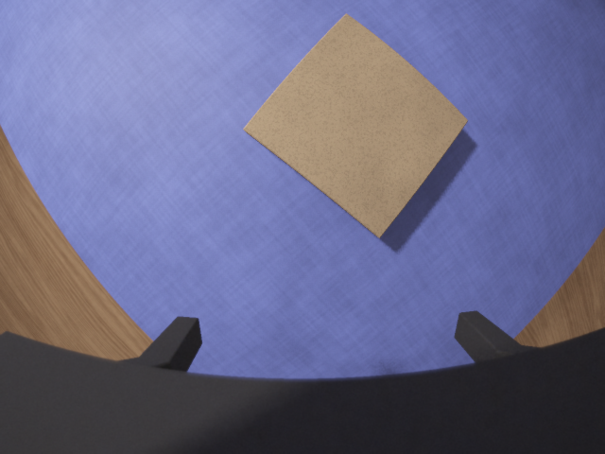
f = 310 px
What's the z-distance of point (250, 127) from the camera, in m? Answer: 0.183
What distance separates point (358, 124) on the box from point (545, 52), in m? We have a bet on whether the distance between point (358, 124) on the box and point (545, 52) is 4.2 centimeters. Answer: 0.238
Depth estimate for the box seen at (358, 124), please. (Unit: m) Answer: 0.186
